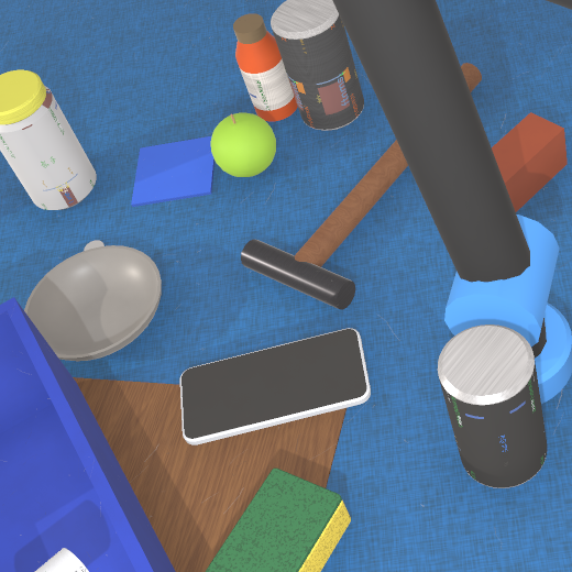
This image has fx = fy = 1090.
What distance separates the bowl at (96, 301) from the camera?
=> About 100 centimetres.
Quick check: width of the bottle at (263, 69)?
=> That'd be about 4.1 centimetres.
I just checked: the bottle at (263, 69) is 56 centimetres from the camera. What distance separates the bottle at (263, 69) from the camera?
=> That's 56 centimetres.
